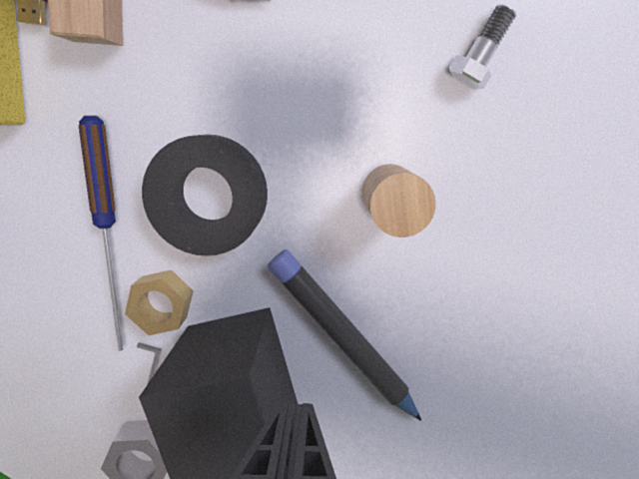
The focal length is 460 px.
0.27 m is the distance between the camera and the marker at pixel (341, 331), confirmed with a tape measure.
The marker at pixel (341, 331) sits 0.27 m from the camera.
